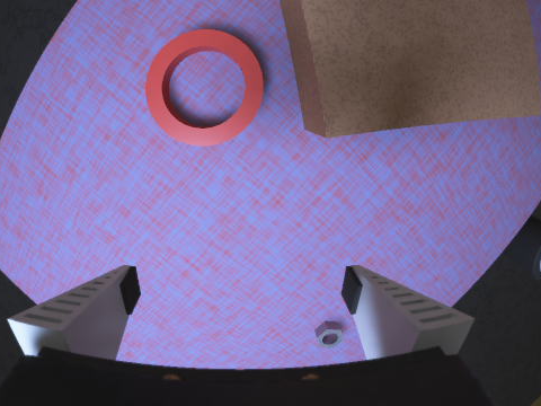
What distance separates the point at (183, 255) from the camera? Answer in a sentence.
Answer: In camera coordinates, the point at (183, 255) has a depth of 325 millimetres.
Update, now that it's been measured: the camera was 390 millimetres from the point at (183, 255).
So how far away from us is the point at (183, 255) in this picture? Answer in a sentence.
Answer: The point at (183, 255) has a depth from the camera of 390 millimetres.
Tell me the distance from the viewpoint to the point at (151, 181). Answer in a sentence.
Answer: The point at (151, 181) has a depth from the camera of 357 millimetres.
